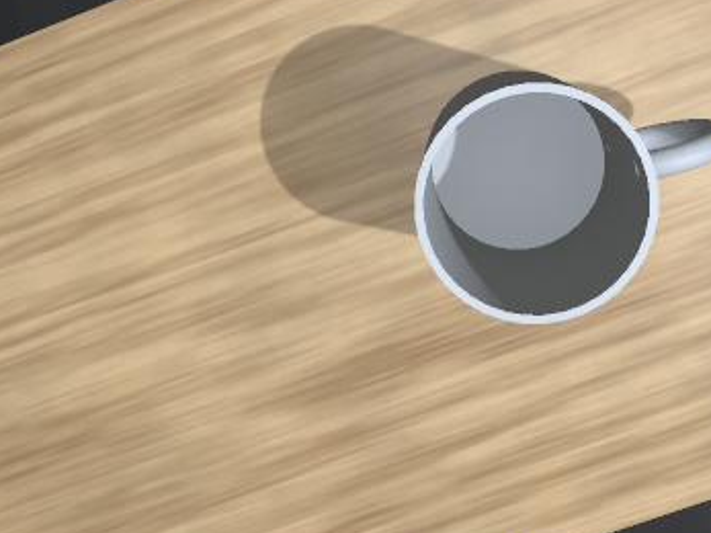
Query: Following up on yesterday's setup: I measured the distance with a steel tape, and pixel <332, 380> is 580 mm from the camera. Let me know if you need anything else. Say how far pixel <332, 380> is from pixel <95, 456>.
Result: 145 mm
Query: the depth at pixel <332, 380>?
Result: 580 mm
